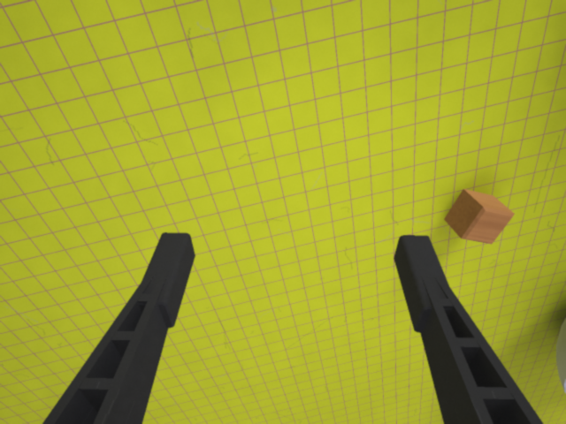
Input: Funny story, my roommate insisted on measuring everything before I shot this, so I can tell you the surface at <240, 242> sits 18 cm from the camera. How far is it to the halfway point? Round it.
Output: Going by the figure you gave, it's 9 cm.
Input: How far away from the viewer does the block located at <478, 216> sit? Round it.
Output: The depth is 17 cm.
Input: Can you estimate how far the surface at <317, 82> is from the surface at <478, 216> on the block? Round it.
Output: Straight line: 10 cm.
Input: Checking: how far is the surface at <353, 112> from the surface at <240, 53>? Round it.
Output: I get 5 cm.
